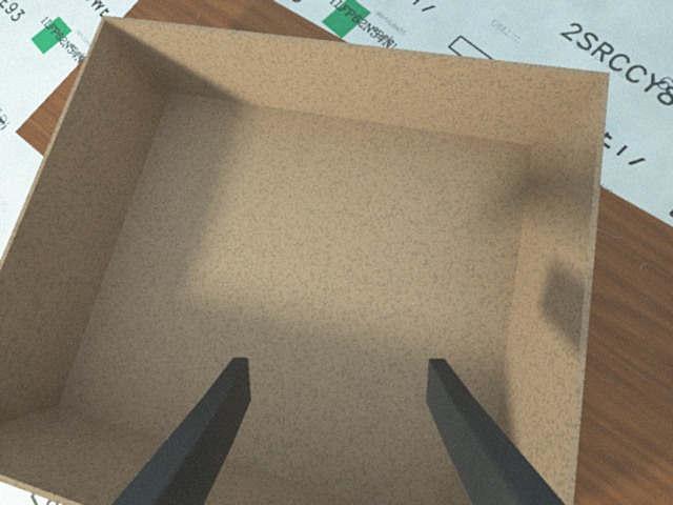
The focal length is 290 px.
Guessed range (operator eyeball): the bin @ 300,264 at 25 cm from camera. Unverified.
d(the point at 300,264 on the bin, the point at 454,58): 16.3 cm
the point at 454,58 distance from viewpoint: 16.8 cm
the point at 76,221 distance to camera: 20.6 cm
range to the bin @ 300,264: 22.4 cm
